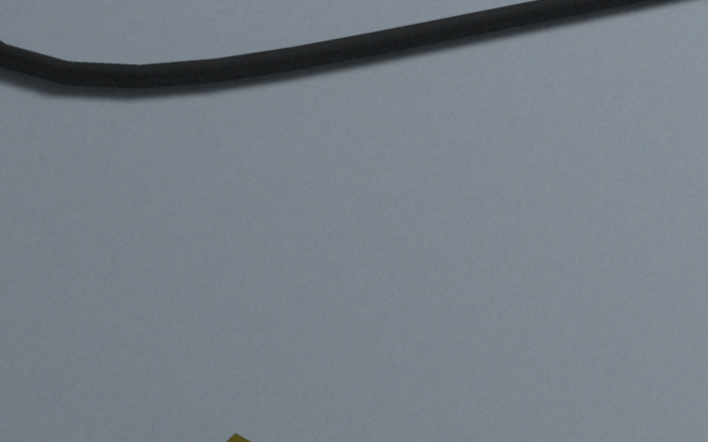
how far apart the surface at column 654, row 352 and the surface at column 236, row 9 0.13 metres.
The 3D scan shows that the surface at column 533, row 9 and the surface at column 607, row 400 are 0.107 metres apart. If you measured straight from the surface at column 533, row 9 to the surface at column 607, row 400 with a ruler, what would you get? 0.107 metres.
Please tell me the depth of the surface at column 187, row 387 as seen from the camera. 0.261 metres.
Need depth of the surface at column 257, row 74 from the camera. 0.324 metres.
